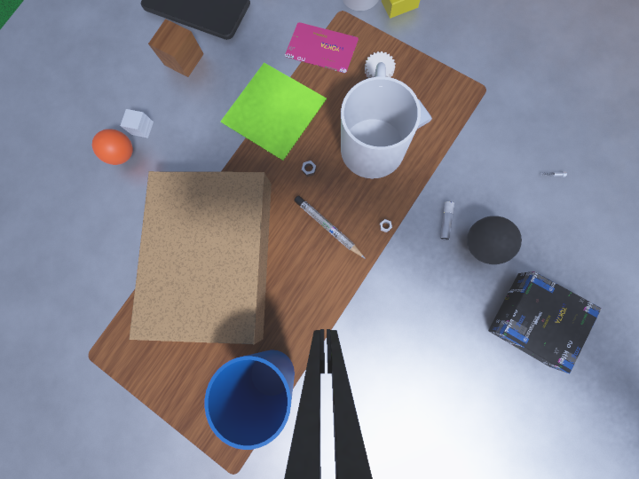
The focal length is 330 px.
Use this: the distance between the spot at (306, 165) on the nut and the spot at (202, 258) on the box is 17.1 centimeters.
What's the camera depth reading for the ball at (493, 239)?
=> 35.1 centimeters.
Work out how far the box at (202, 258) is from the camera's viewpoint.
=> 37.4 centimeters.
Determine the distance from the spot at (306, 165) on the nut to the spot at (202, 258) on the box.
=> 17.1 centimeters.
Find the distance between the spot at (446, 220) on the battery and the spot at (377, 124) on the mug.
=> 15 centimeters.
